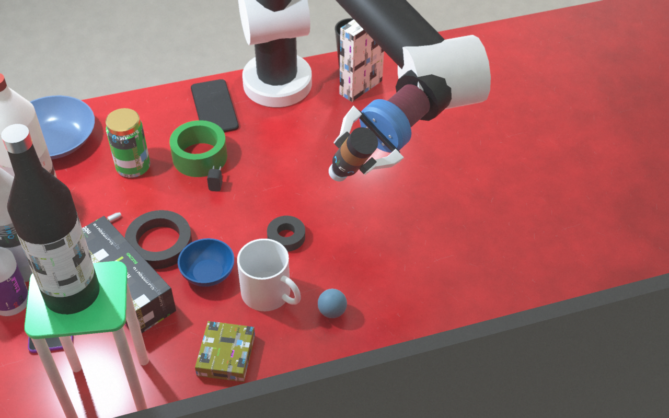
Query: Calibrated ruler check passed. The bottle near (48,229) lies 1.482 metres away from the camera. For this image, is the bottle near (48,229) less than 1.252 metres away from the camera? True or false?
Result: False.
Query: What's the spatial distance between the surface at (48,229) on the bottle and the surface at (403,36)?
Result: 0.859 metres.
